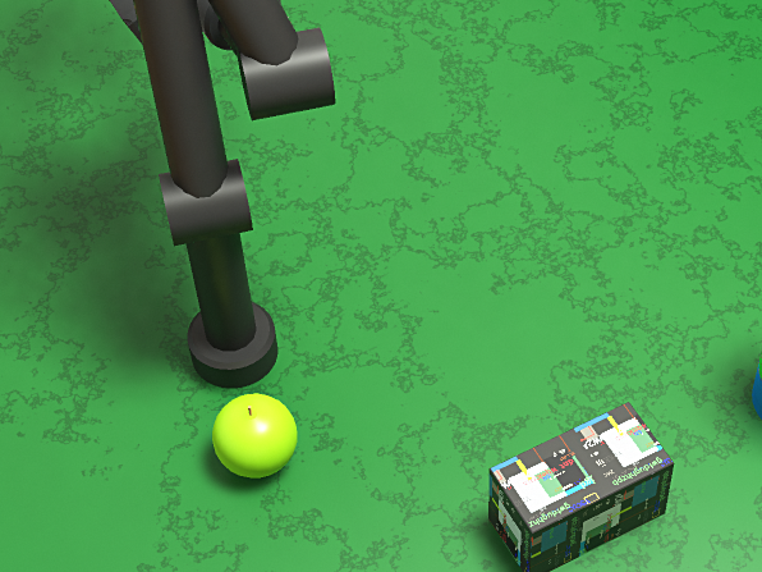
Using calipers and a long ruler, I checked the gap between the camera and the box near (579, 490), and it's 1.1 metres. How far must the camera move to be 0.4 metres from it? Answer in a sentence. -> Going by the figure you gave, it's 0.7 metres.
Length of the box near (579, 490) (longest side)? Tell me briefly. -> 0.12 metres end to end.
